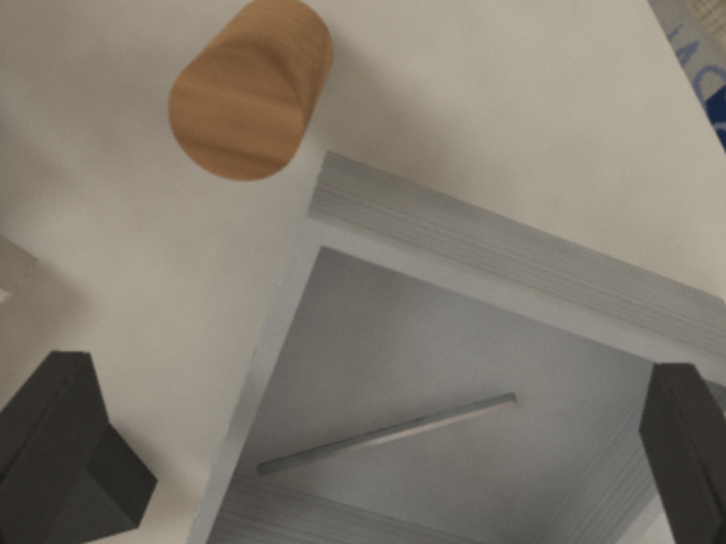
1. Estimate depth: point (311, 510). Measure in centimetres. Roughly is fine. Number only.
24
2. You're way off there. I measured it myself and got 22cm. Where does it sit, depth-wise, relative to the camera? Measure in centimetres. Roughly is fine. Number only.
22
